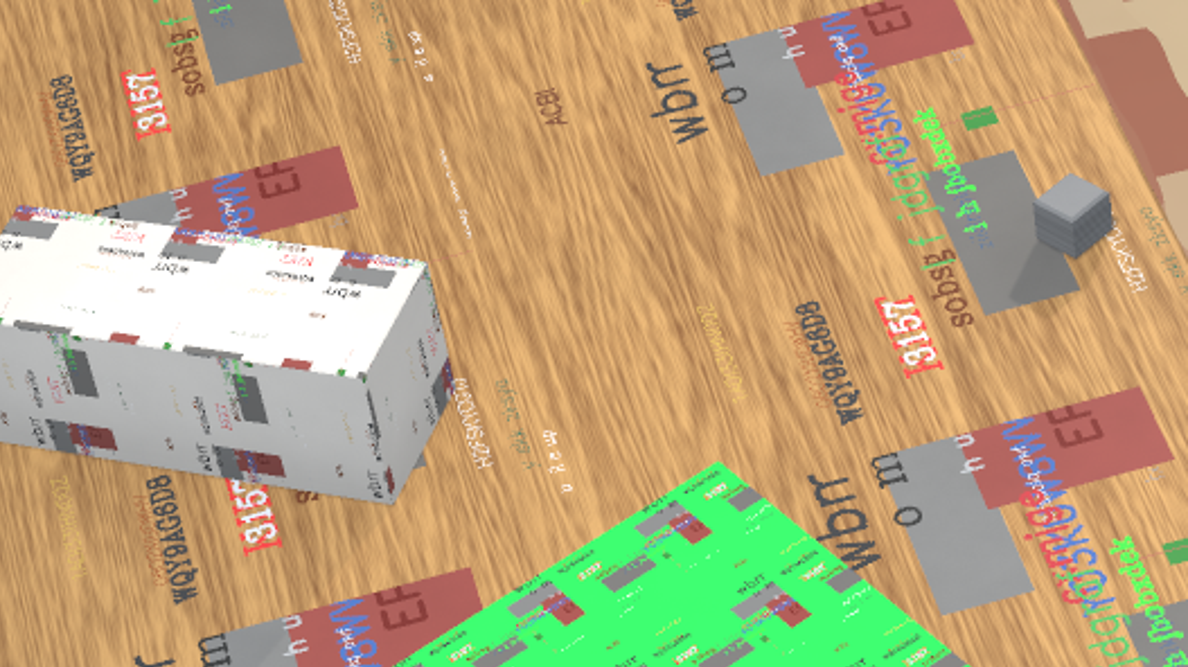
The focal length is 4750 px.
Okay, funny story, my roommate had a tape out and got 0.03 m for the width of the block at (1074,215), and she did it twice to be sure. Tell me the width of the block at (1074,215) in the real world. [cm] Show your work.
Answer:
Real size = 3.0 cm (your figure)
Answer: 3.0 cm
